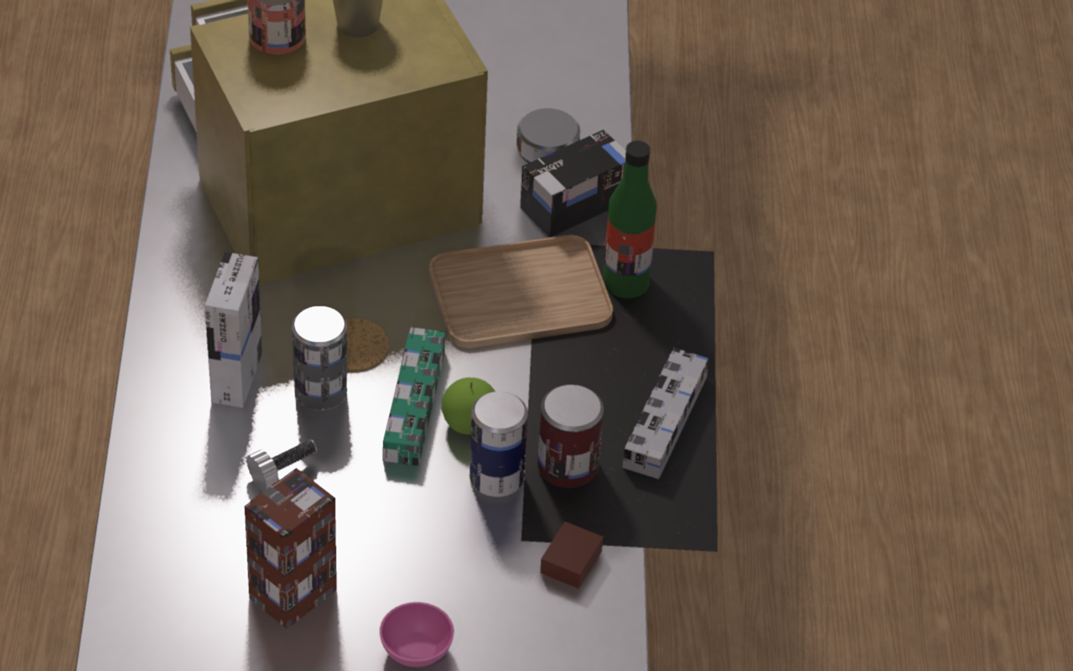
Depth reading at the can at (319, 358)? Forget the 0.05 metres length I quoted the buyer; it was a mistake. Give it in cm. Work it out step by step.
Physical size ≈ 13.1 cm
Endpoints: (318, 307), (320, 409)
Size in pixels = √((320 − 318)² + (409 − 307)²) = 102 px
Focal length ≈ 2800 px
Depth = focal length × physical size / size in pixels = 2800 × 13.1 / 102 = 359.6 cm
